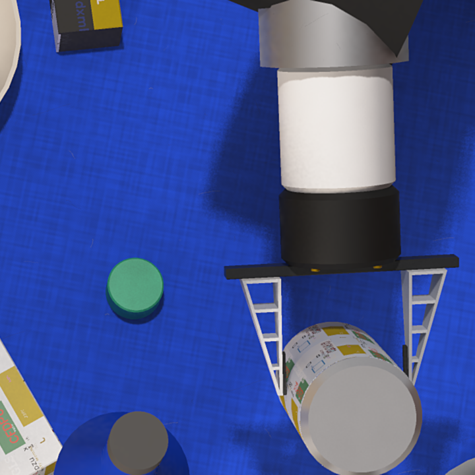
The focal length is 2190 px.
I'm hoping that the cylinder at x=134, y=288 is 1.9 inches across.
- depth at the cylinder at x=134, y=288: 56 inches.
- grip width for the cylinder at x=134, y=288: 1.4 inches.
